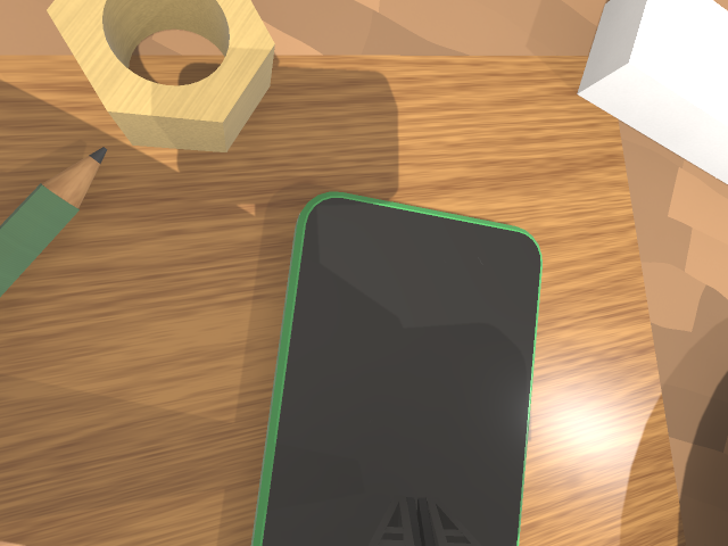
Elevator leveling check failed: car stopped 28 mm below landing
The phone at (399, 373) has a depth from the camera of 113 mm.
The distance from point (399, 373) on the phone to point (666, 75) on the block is 120 mm.
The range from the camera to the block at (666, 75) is 128 mm.
